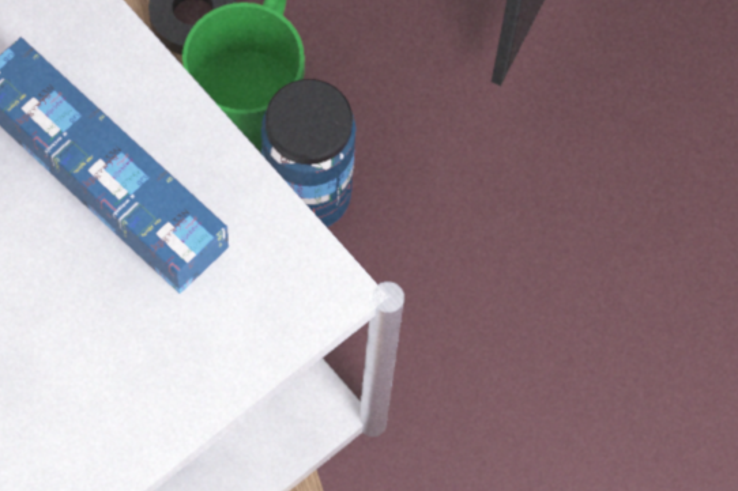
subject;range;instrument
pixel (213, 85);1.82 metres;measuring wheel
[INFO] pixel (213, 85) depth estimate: 1.82 metres
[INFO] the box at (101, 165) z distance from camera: 1.46 metres
